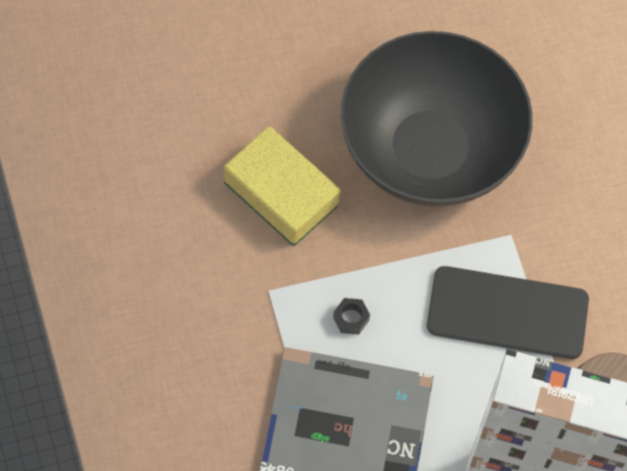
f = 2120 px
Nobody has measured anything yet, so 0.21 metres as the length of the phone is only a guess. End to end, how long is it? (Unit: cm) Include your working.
Distance ≈ 213.8 cm
Edge pixels: (431, 299), (585, 325)
Span in pixels = √((585 - 431)² + (325 - 299)²) = 156 px
Real span = distance × span in pixels / focal length = 213.8 × 156 / 2120 = 15.7 cm
